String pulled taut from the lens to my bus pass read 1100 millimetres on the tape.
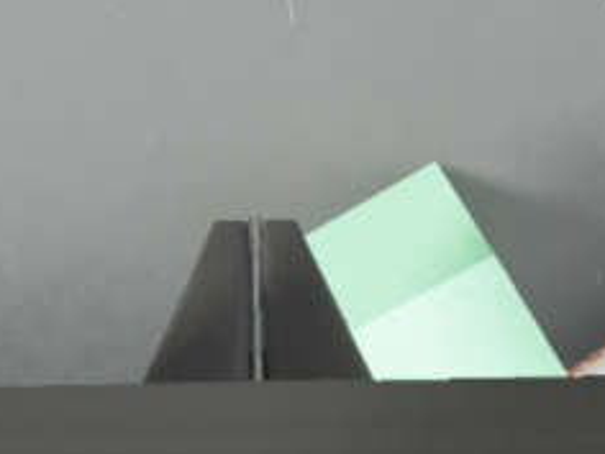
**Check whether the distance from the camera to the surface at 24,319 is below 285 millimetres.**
Yes.

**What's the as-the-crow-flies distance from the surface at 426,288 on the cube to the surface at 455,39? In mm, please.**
69 millimetres.

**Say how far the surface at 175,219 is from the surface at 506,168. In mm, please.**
95 millimetres.

